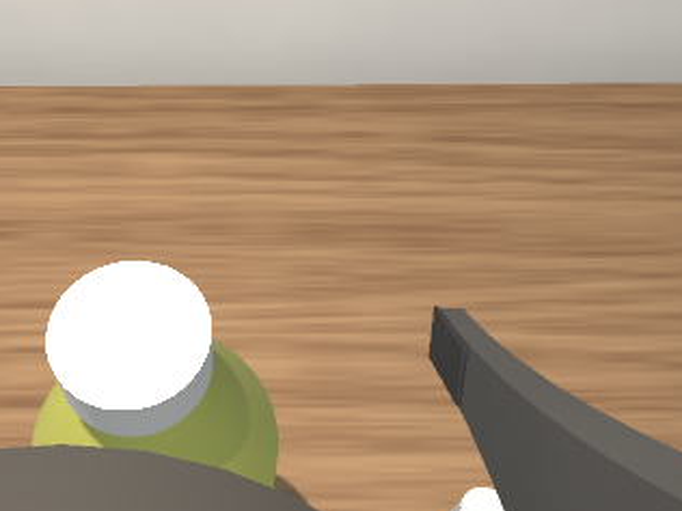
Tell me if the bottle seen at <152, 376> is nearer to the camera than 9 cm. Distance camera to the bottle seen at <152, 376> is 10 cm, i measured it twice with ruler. no
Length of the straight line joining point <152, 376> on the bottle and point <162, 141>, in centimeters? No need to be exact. approximately 23 cm
